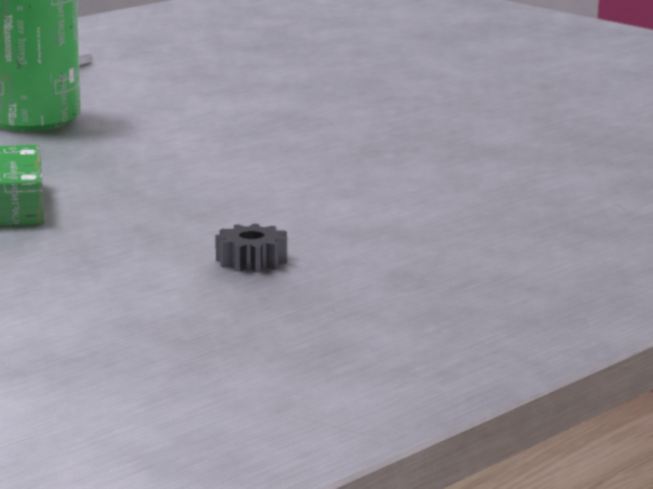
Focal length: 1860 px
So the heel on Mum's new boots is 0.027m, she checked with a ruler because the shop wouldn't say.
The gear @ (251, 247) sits 1.114m from the camera.
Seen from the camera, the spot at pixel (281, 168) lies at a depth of 1.314m.
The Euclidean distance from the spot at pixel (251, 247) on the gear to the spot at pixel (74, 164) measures 0.251m.
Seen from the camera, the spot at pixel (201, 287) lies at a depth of 1.091m.
